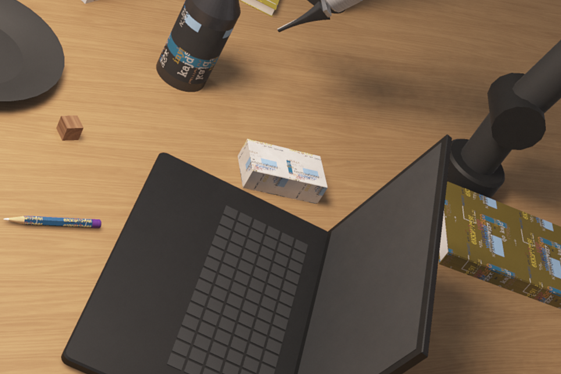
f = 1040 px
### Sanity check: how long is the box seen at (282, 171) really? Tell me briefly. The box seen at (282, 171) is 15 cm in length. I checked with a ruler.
It's 15 cm long.

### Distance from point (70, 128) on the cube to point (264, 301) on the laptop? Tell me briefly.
Straight line: 39.9 cm.

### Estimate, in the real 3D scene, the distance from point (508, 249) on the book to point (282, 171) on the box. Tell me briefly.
I get 46.1 cm.

